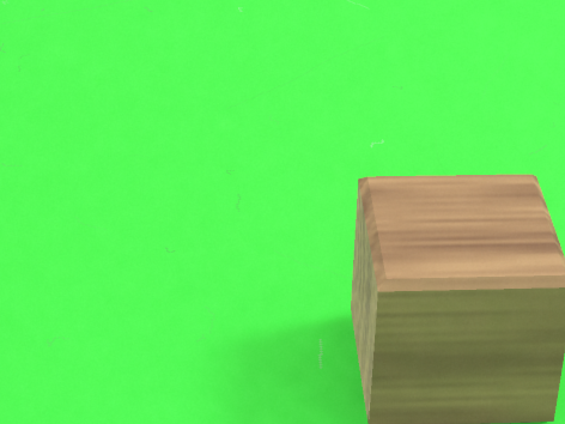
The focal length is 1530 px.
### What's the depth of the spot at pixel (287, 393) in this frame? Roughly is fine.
Approximately 27 centimeters.

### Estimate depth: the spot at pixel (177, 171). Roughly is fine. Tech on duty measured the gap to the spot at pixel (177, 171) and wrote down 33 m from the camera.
33 m can't be right. It looks like about 33 centimeters.

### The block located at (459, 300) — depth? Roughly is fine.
25 centimeters, roughly.

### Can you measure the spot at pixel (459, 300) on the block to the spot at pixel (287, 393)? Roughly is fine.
The distance is about 4 centimeters.

